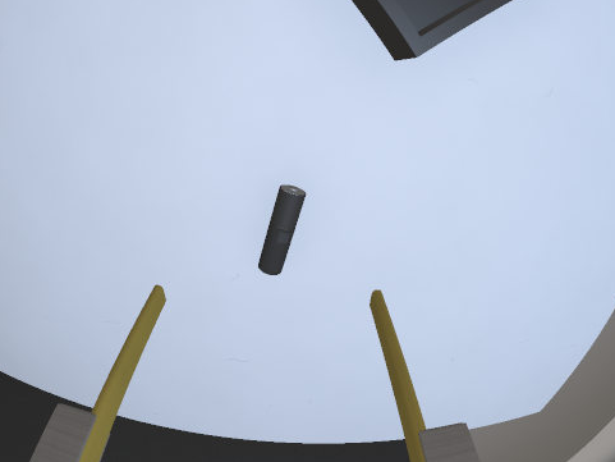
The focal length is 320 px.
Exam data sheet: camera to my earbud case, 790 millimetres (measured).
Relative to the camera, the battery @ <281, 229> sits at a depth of 168 millimetres.
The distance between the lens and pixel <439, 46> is 141 millimetres.
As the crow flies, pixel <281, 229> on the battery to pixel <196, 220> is 52 millimetres.
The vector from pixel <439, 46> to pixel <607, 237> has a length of 234 millimetres.
